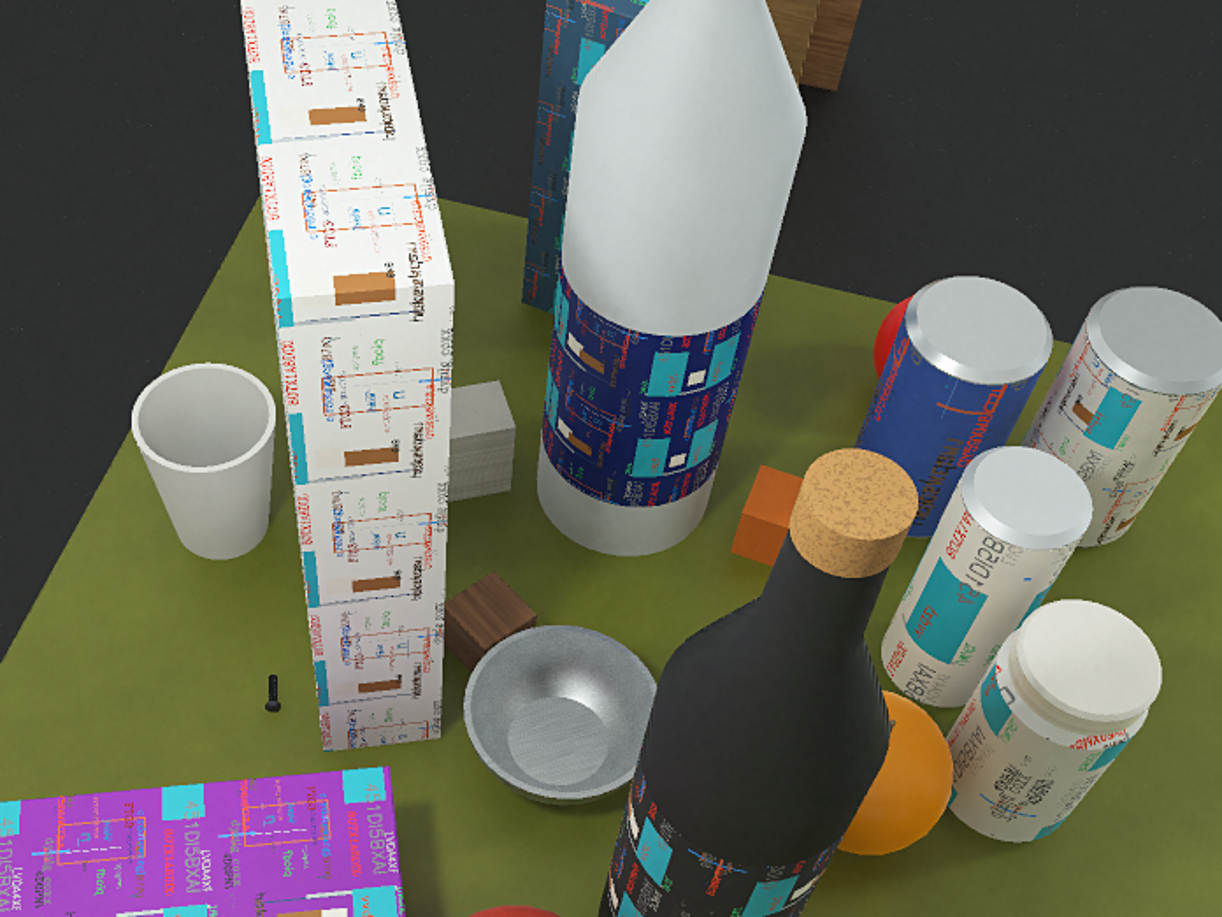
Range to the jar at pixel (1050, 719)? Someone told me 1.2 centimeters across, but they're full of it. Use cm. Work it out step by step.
True size: about 5.9 cm
Opposite edges: (982, 678), (1111, 764)
Size in pixels = sqrt((1111 - 982)^2 + (764 - 678)^2) = 155 px
Focal length: about 1520 px
Distance from the camera = focal length * true size / size in pixels = 1520 * 5.9 / 155 = 57.9 cm
